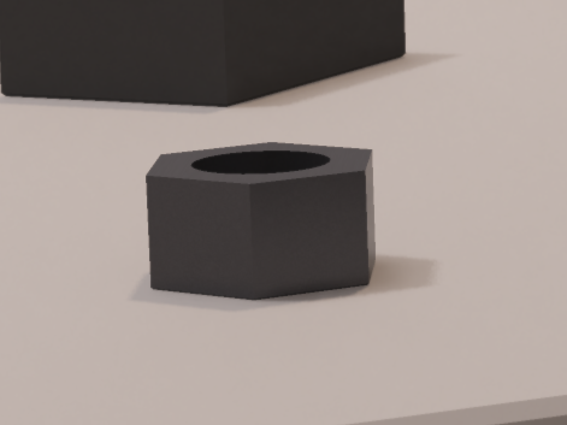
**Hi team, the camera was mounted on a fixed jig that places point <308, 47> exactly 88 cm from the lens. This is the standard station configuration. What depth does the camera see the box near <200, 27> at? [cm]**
84 cm.

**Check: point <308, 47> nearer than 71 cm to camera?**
No.

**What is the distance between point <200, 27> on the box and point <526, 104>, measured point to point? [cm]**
9 cm.

